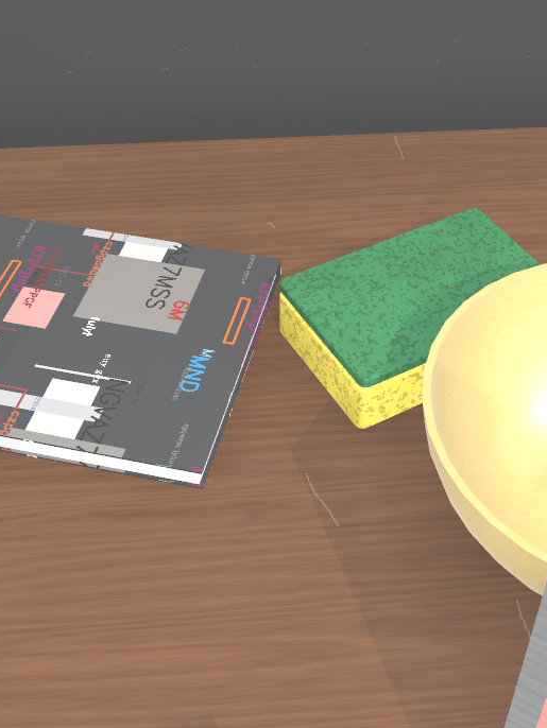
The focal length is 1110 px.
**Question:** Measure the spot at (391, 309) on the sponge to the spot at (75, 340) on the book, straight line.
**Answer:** 14 centimeters

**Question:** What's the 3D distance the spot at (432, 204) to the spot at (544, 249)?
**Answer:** 6.5 centimeters

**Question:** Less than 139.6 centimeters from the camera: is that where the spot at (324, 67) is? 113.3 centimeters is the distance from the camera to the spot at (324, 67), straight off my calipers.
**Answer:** Yes

